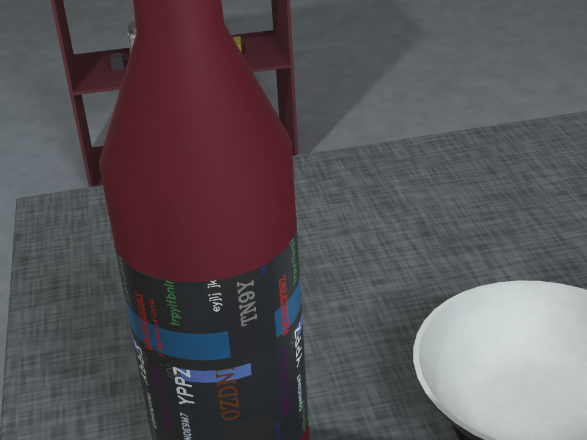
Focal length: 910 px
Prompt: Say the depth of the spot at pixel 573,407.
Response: 48cm

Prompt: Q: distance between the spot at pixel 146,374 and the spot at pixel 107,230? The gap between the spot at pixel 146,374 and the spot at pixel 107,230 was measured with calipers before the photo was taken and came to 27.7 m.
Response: I think there's been a mix-up: it looks like 27.7cm, not 27.7 m.

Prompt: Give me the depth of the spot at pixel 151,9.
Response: 31.2cm

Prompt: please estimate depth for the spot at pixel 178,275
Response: 34.5cm

